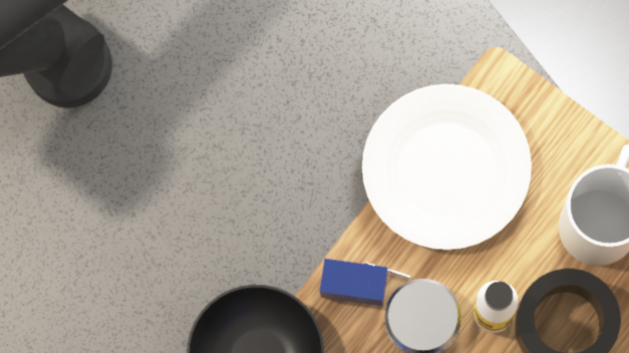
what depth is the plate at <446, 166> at 2.05 metres
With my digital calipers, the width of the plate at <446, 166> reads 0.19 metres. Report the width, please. 0.19 metres
